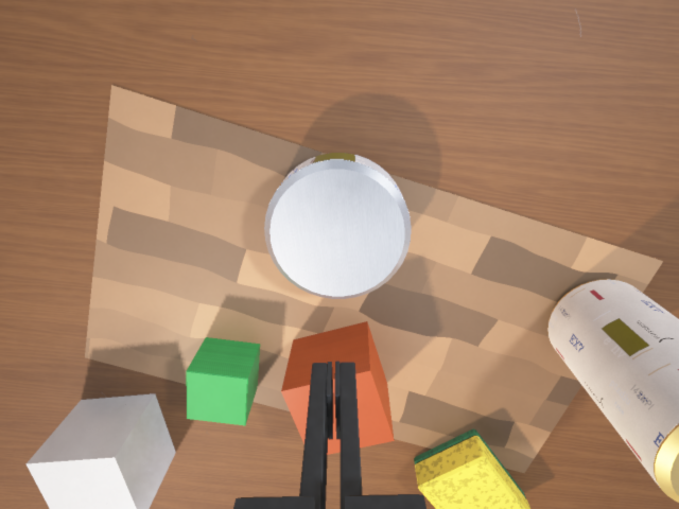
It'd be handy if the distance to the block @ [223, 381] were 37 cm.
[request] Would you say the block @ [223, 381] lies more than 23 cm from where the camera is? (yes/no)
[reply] yes
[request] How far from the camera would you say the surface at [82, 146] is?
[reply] about 26.4 cm
